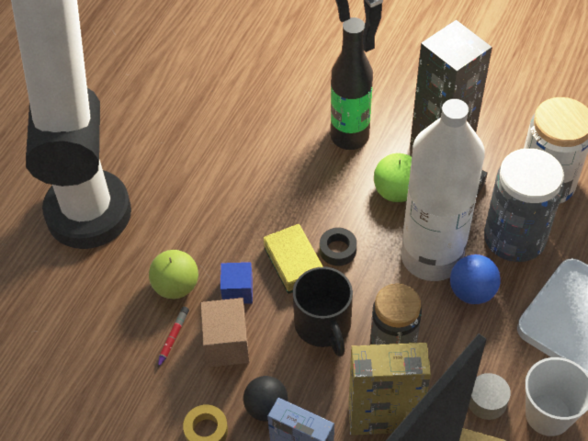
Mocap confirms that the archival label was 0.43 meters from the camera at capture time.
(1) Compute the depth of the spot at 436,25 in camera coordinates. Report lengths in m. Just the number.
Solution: 1.7
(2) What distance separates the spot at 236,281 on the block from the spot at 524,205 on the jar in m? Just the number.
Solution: 0.4
